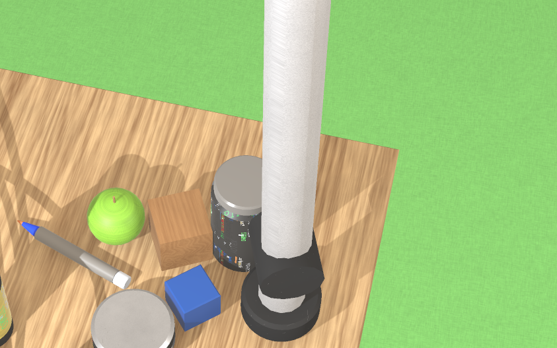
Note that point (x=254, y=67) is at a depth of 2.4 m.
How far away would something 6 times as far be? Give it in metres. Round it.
14.4 m
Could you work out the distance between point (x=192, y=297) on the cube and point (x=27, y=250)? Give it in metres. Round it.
Approximately 0.2 m
